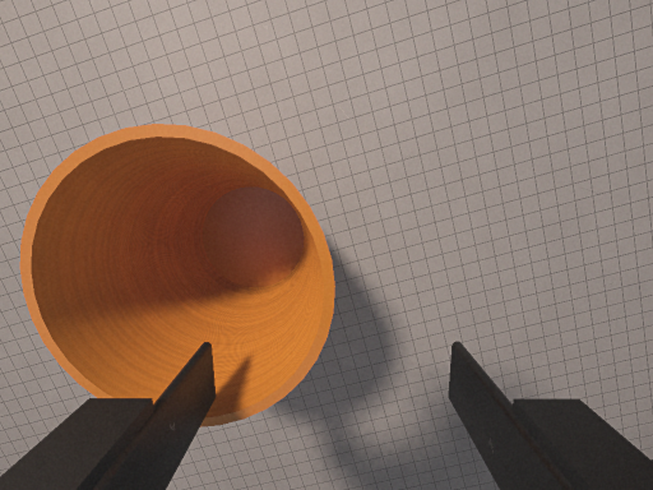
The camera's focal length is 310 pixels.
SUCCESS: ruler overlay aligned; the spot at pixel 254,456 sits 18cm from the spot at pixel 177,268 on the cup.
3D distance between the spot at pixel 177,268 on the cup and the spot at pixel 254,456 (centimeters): 18
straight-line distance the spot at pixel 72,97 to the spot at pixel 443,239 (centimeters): 27.2
